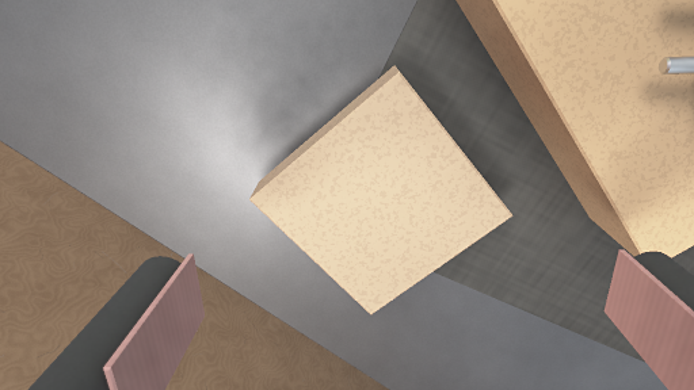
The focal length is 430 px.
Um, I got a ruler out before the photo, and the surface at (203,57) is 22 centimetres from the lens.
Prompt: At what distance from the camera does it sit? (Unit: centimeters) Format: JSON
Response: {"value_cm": 22}

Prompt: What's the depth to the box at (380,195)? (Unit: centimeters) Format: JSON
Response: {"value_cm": 21.6}

